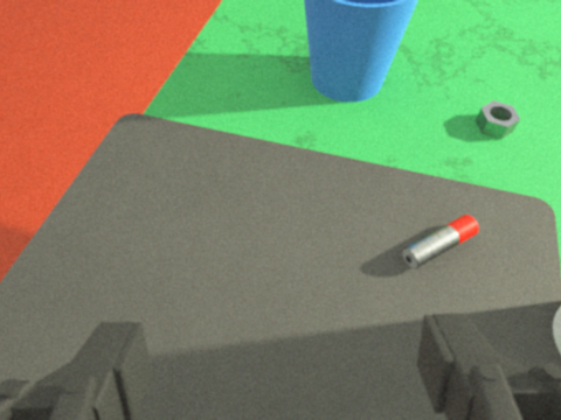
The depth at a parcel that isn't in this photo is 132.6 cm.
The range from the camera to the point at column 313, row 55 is 34.4 cm.
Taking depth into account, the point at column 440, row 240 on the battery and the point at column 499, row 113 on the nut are 14.3 cm apart.
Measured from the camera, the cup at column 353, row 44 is 31.1 cm away.
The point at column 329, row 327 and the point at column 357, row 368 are 2.6 cm apart.
